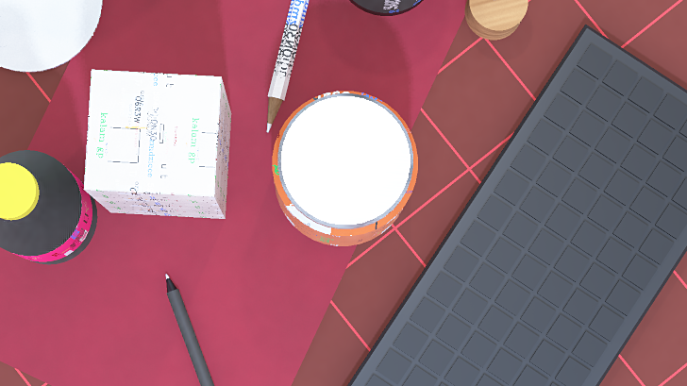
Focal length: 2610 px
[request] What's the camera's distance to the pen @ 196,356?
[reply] That's 1.62 meters.
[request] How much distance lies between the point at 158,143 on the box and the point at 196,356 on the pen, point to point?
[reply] It's about 0.23 meters.
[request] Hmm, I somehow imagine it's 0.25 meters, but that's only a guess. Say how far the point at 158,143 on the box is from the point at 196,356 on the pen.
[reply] Roughly 0.23 meters.
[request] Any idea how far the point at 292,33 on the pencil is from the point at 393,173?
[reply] Just about 0.18 meters.
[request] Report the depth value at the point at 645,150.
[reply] Close to 1.63 meters.
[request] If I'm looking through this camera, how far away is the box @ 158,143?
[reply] It's 1.43 meters away.
